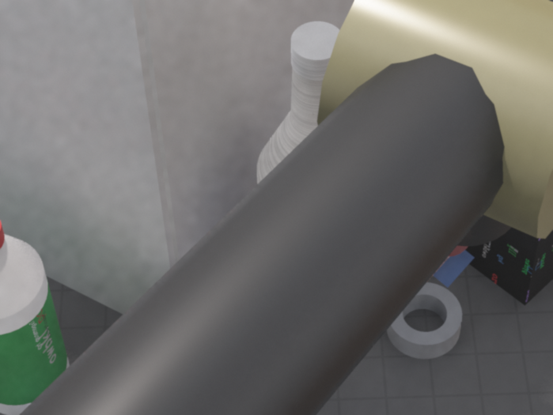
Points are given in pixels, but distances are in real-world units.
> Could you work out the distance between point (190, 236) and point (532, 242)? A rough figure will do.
0.24 metres
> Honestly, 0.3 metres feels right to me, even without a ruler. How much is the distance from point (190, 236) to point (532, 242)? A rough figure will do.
0.24 metres
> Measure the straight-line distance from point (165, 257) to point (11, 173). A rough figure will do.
0.13 metres
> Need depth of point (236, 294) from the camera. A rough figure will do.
0.5 metres
